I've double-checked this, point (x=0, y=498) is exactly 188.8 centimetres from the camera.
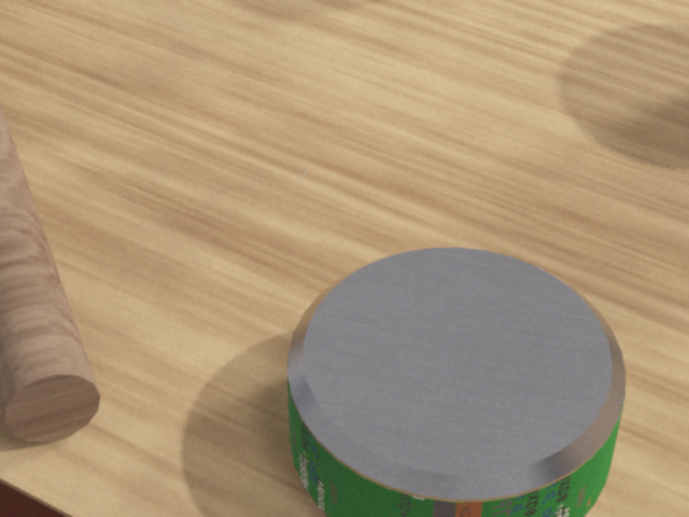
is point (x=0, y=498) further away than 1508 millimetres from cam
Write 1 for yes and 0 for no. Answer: 1
